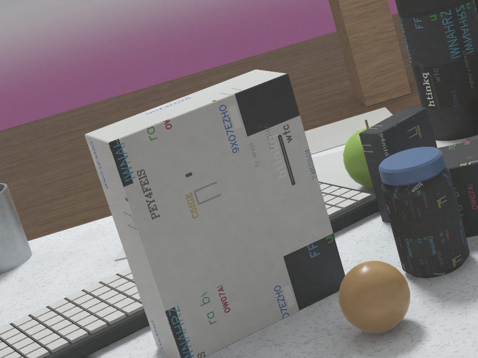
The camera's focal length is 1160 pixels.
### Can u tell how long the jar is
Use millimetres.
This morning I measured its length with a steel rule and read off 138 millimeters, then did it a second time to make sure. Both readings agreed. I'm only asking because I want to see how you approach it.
138

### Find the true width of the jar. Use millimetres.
73

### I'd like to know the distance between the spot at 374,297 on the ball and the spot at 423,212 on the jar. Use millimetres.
137

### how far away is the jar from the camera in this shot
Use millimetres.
1195

